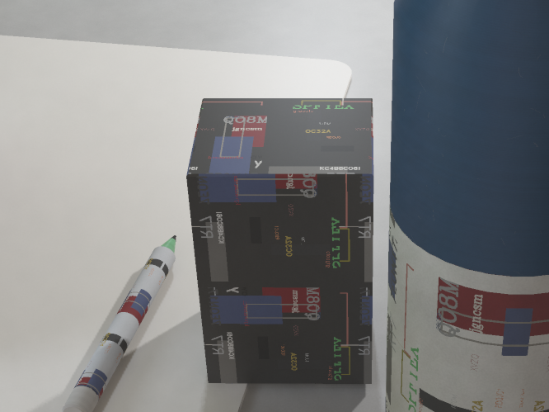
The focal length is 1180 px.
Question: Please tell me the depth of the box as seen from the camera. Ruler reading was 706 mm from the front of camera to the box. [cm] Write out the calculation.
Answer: Depth = 70.6 cm, as given
There's nothing to calculate: the depth is 70.6 cm.
